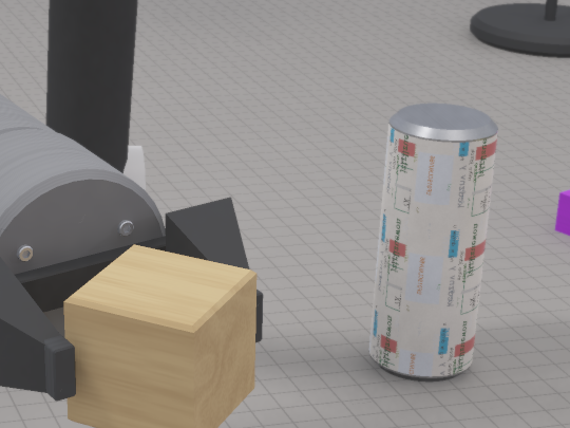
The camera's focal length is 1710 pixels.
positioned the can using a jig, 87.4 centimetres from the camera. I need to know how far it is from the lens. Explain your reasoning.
Distance ≈ 87.4 cm (as stated)
There's nothing to calculate: the depth is 87.4 cm.
